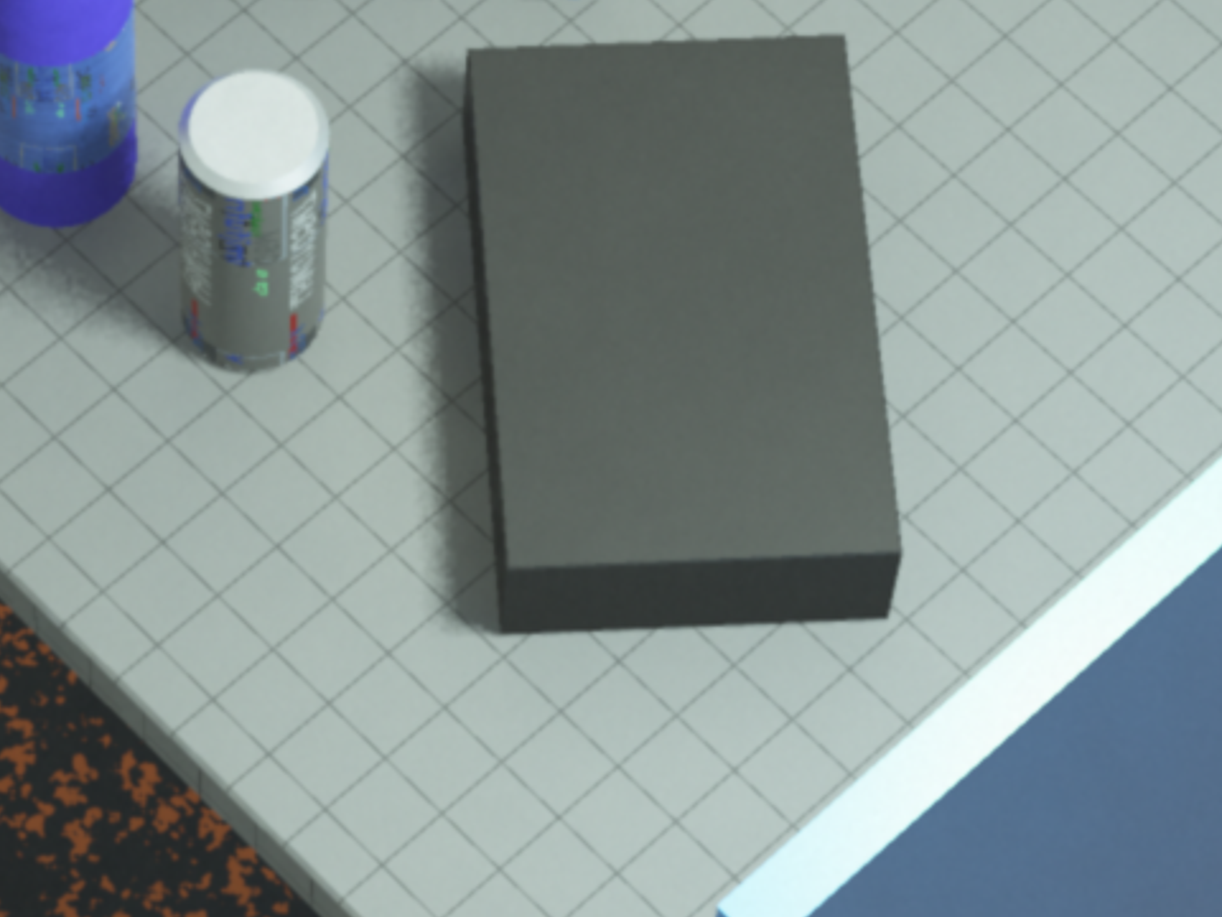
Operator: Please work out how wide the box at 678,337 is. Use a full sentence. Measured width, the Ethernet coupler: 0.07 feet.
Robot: The box at 678,337 has a width of 0.5 feet.
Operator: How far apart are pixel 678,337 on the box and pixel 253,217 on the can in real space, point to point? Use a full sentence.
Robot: The straight-line distance between pixel 678,337 on the box and pixel 253,217 on the can is 0.5 feet.
